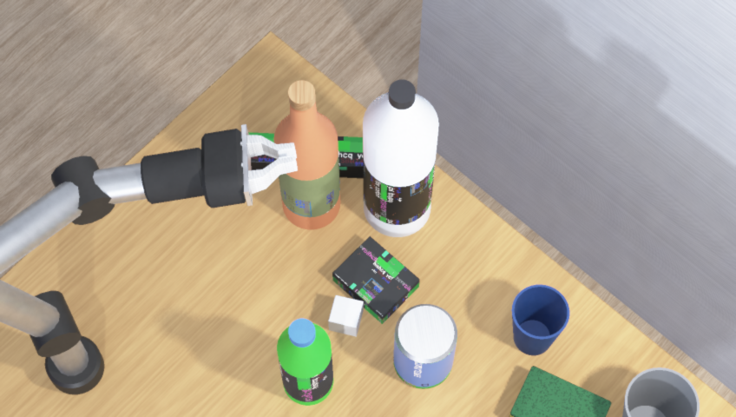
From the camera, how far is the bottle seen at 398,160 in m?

about 1.66 metres

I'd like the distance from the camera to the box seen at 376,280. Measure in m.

about 1.81 metres

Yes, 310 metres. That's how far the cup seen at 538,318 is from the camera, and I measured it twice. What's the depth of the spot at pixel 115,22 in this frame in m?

about 2.96 metres

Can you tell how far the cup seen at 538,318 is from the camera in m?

About 1.81 metres, going by the photo. Is 310 metres a typo?

